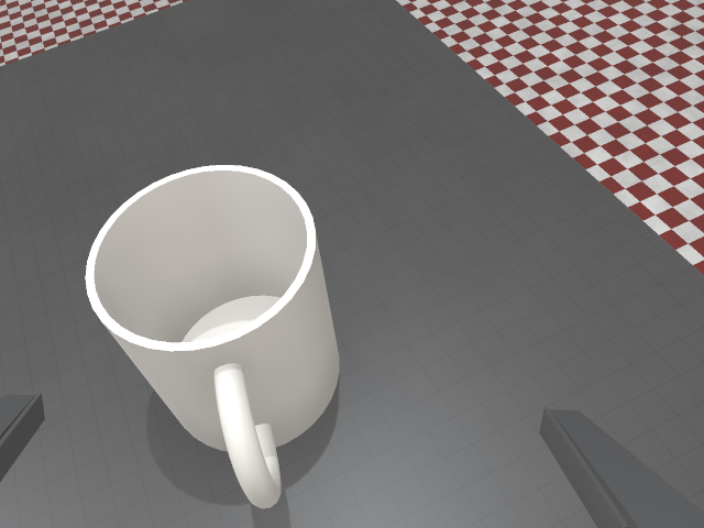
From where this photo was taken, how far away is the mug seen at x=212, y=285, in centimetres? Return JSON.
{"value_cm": 28}
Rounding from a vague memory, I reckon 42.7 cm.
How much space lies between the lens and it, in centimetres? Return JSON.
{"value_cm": 28}
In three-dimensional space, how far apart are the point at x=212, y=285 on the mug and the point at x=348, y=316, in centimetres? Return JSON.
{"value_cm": 6.7}
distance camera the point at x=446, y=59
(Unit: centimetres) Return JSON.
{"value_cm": 40.4}
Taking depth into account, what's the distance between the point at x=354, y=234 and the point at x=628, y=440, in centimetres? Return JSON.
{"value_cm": 15.7}
